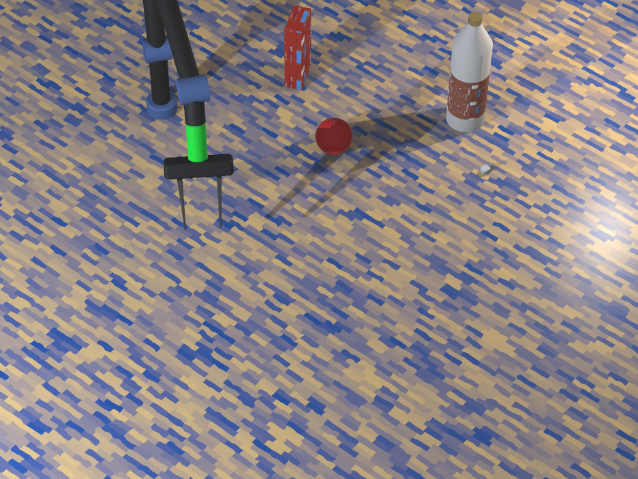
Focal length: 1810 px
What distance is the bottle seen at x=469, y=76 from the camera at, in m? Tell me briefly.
3.97 m from the camera.
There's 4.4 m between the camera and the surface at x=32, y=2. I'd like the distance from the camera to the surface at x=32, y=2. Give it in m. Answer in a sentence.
The stated value is 4.4 m.
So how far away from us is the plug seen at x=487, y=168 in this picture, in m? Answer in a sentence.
That's 4.03 m.
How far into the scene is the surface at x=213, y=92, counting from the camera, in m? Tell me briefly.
Depth: 4.2 m.
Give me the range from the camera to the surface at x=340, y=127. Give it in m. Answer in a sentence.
It's 4.03 m away.
